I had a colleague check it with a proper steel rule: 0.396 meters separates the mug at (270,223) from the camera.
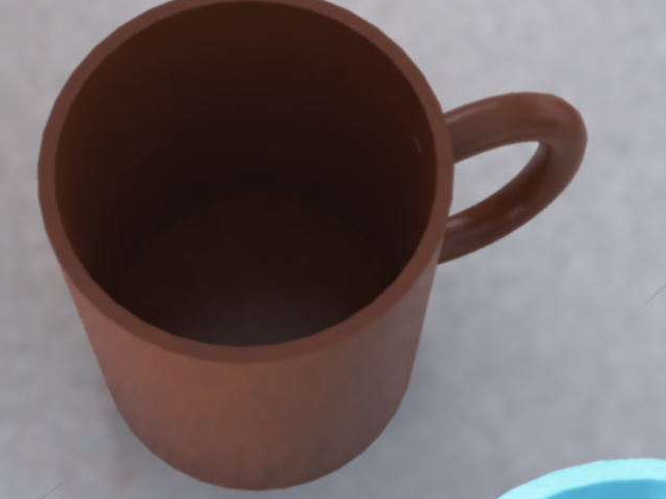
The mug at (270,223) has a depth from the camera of 0.396 meters.
